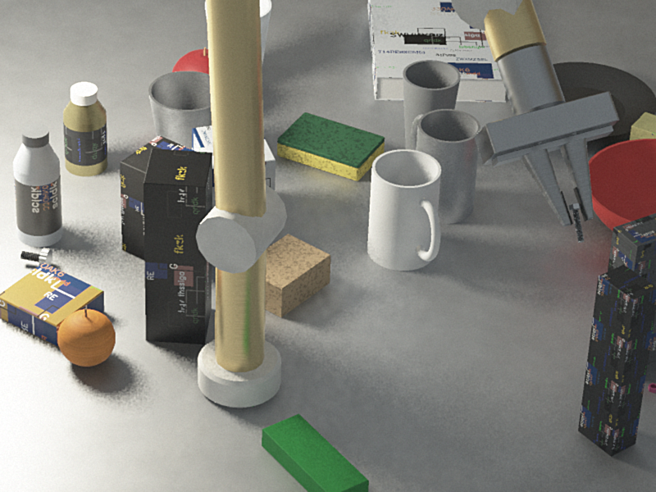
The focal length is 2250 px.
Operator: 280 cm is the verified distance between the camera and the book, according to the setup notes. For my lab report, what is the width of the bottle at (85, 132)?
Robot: The true width of the bottle at (85, 132) is 5 cm.
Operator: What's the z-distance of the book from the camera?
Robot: Along the camera's viewing axis, the book is 280 cm out.
